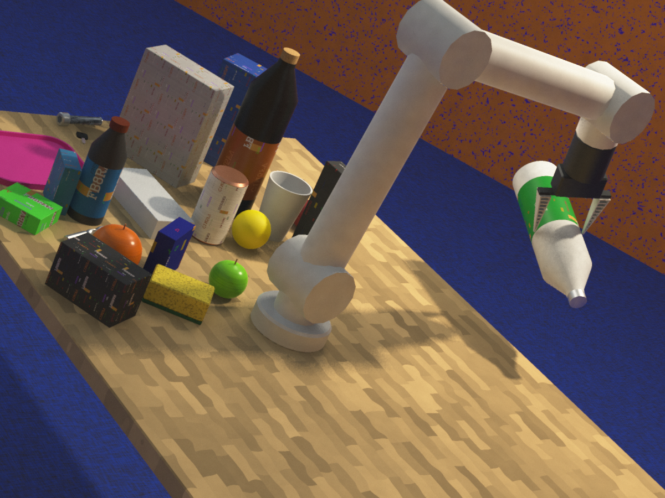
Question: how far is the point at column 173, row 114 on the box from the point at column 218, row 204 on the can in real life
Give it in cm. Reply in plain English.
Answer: Straight-line distance, the point at column 218, row 204 on the can to the point at column 173, row 114 on the box: 24 cm.

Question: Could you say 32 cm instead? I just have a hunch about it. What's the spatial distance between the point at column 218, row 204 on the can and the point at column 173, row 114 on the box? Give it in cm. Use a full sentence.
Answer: The straight-line distance between the point at column 218, row 204 on the can and the point at column 173, row 114 on the box is 24 cm.

